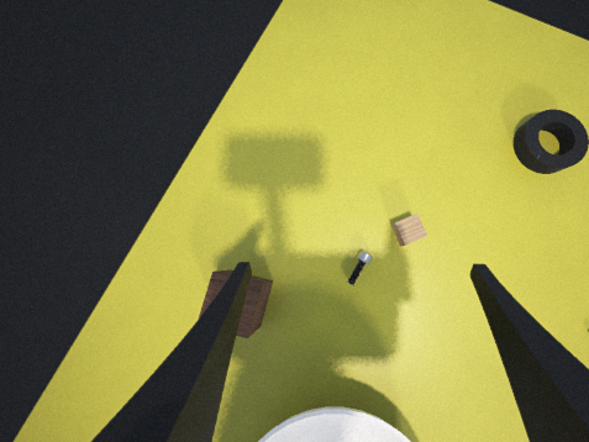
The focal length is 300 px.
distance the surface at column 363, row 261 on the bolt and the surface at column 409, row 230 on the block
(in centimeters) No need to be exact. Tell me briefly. 5 cm or so.
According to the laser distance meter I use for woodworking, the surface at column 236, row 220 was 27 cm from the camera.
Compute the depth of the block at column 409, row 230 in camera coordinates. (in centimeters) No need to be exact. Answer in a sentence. The depth is 23 cm.
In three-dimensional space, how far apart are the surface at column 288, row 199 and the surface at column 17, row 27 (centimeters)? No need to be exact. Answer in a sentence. It comes to 183 cm.
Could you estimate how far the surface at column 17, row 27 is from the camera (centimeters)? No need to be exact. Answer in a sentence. That's 142 cm.
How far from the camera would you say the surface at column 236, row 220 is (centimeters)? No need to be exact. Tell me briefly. 27 cm from the camera.
